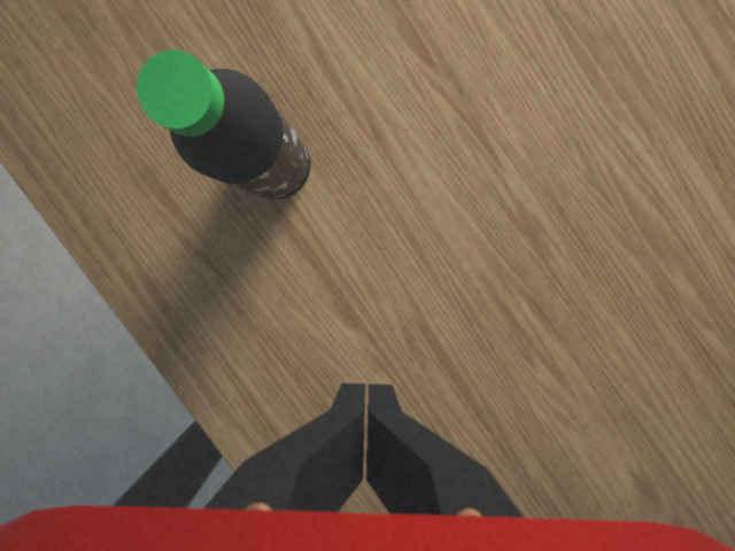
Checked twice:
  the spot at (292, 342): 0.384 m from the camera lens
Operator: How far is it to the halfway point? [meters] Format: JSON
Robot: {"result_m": 0.192}
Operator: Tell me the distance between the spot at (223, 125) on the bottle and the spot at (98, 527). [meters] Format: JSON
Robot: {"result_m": 0.184}
